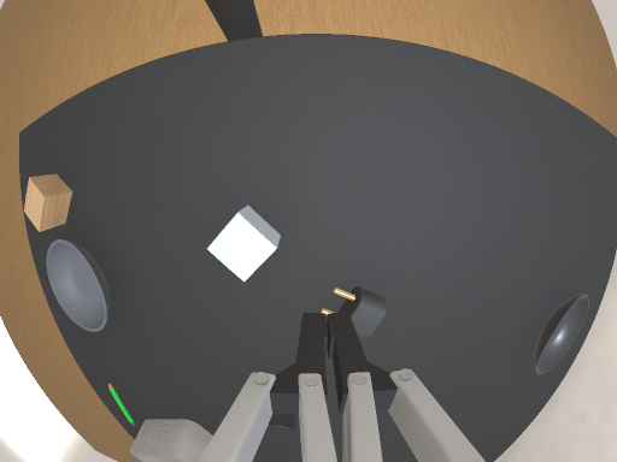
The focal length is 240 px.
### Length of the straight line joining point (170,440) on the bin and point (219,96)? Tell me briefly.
37.3 cm

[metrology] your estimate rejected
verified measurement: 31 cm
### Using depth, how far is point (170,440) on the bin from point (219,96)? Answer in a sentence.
No need to estimate: it's 31 cm.

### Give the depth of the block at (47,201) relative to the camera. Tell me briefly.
10.1 cm from the camera.

